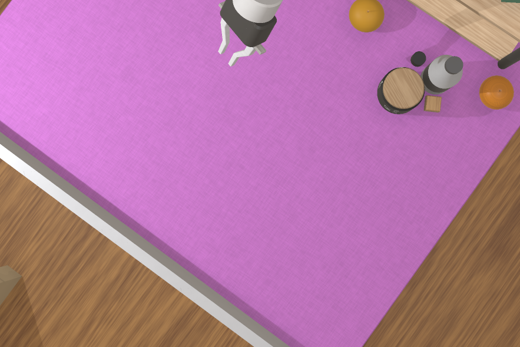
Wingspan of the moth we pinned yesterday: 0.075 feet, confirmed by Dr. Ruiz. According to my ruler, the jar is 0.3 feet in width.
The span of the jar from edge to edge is 0.3 feet.
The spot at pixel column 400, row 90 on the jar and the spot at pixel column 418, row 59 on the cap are 0.4 feet apart.
